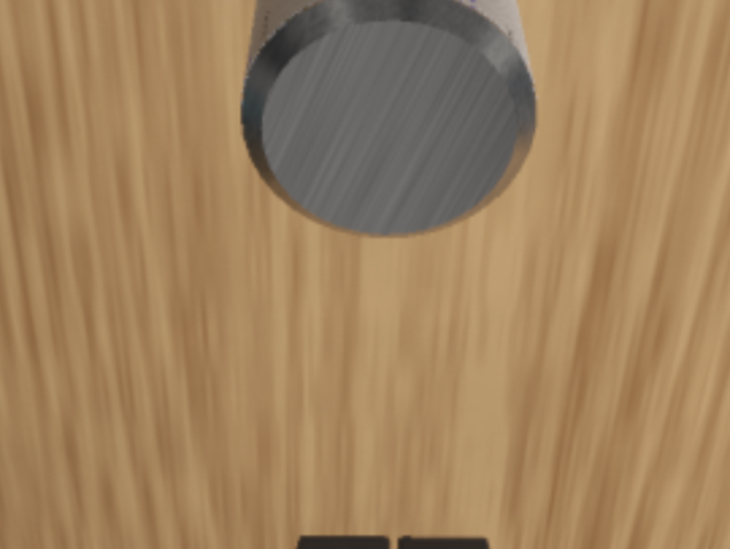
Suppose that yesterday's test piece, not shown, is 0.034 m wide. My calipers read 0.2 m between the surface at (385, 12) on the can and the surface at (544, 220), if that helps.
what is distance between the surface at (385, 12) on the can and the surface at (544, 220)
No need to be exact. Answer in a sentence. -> The segment joining the surface at (385, 12) on the can and the surface at (544, 220) has a length of 0.2 m.
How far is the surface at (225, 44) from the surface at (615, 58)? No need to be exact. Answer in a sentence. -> Measured point to point, the surface at (225, 44) and the surface at (615, 58) are 0.11 m apart.
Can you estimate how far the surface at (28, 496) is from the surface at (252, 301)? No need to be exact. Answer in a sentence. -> As the crow flies, the surface at (252, 301) to the surface at (28, 496) is 0.13 m.
